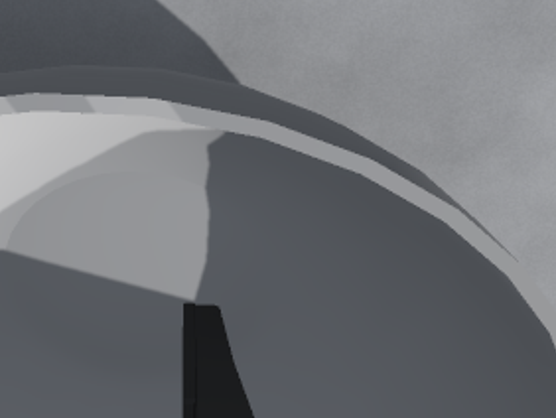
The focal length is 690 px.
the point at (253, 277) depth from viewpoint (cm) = 20.7
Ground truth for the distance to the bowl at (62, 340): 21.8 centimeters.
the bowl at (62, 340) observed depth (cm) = 21.8
